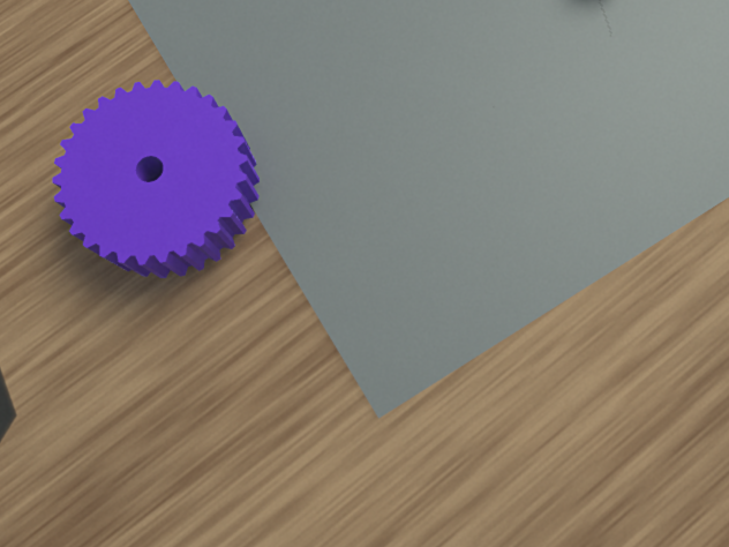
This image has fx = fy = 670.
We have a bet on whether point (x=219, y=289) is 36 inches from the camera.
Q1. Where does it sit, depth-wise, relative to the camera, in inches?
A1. ~6.6 inches

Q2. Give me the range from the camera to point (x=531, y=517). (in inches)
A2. ~6 inches

